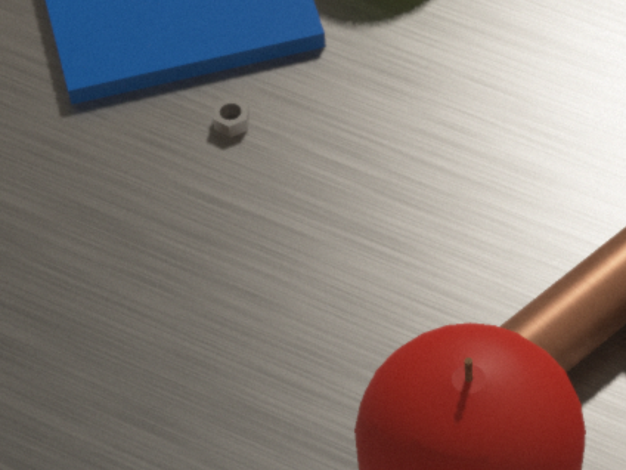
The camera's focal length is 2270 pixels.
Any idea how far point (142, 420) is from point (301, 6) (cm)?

19.3 centimeters

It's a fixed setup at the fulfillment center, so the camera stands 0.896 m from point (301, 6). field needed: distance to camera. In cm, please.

The camera is 89.6 centimeters from point (301, 6).

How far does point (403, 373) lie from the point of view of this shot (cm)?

That's 72 centimeters.

